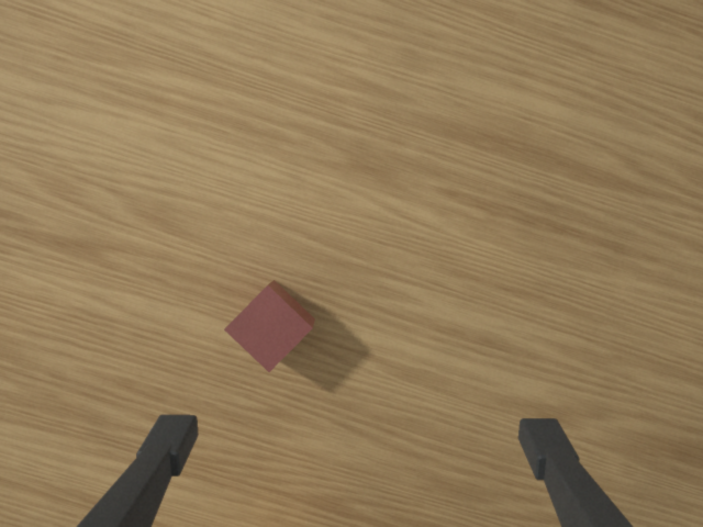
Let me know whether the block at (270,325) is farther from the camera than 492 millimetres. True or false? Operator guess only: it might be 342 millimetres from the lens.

false

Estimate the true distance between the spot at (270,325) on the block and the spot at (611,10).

272 millimetres

